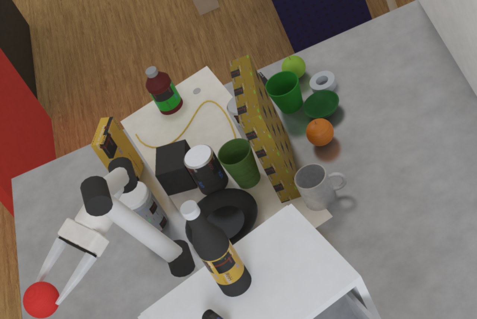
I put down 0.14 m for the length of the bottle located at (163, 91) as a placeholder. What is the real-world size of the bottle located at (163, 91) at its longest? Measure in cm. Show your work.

Depth ≈ 264.4 cm
Opposite edges: (148, 67), (175, 112)
Span in pixels = √((175 - 148)² + (112 - 67)²) = 52 px
Focal length ≈ 1020 px
Actual span = depth × span in pixels / focal length = 264.4 × 52 / 1020 = 13.5 cm
